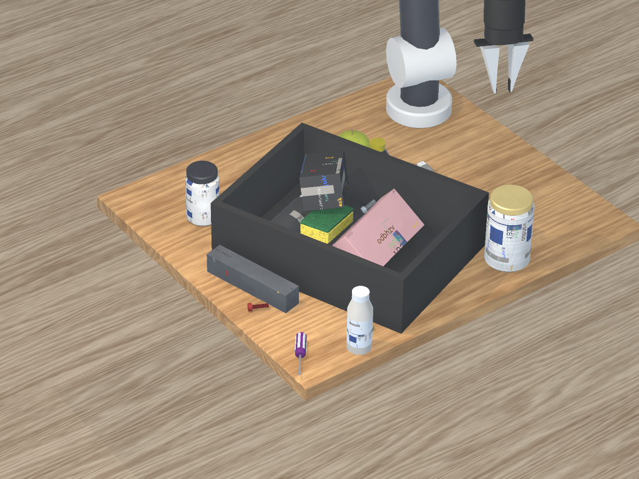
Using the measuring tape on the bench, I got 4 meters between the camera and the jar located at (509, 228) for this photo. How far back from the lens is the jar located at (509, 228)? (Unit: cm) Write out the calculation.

Depth = 400.0 cm (from the question)
Answer: 400.0 cm
